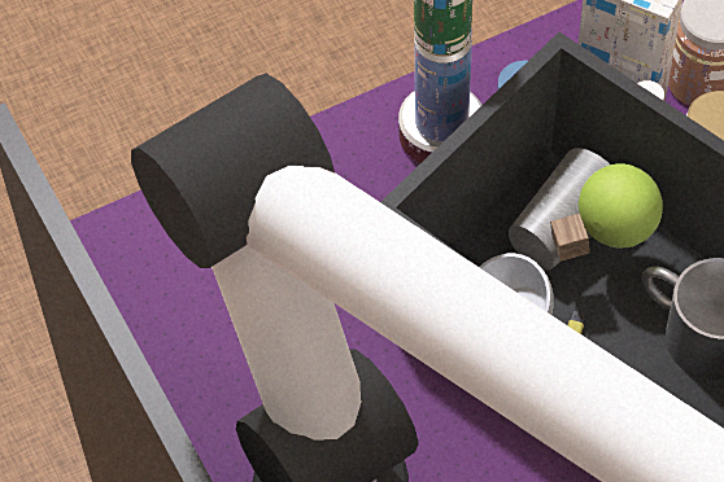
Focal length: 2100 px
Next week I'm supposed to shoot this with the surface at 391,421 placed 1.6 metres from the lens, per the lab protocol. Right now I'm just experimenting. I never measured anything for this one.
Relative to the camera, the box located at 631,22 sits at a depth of 2 metres.
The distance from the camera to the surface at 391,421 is 1.7 metres.
